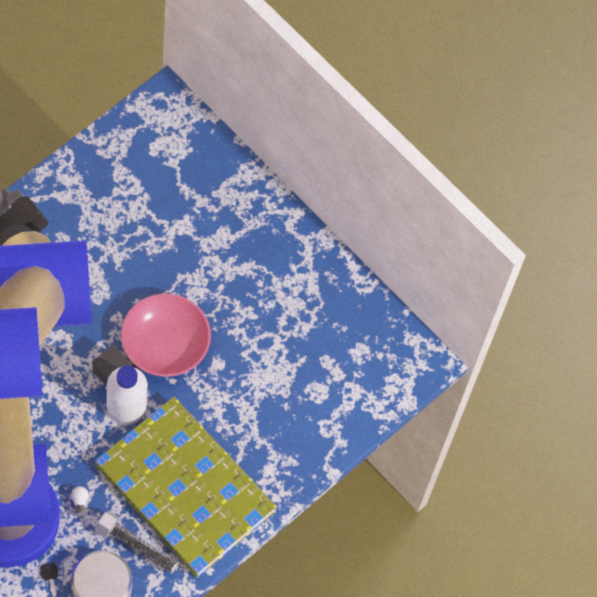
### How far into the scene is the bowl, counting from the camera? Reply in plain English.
Estimated at 11.4 ft.

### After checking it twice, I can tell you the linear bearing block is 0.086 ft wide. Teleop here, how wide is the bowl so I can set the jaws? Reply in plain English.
That'd be about 0.4 ft.

